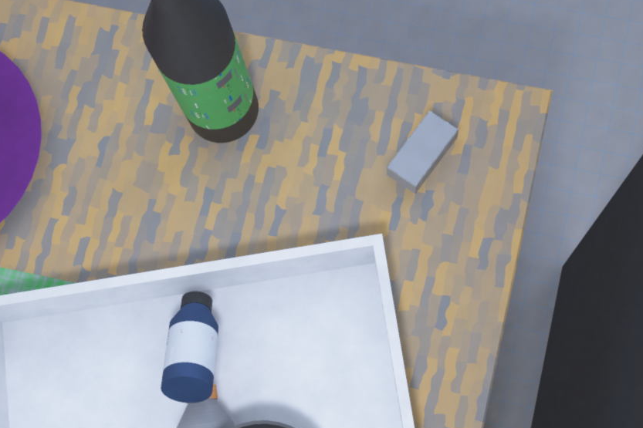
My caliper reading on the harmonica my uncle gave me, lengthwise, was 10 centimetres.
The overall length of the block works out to 7.8 centimetres.
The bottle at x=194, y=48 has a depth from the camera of 82.3 centimetres.
